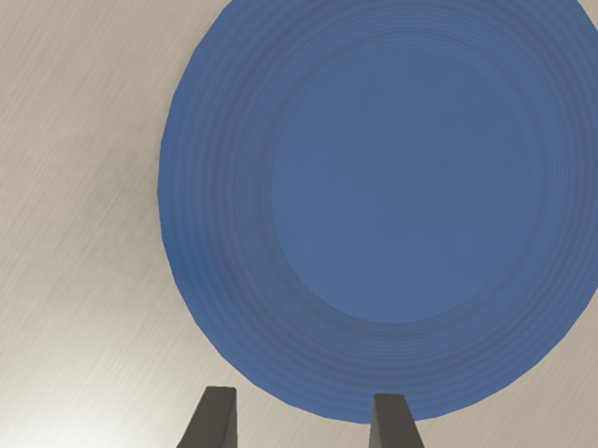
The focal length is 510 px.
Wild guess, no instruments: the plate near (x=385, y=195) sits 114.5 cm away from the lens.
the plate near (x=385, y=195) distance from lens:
23.8 cm
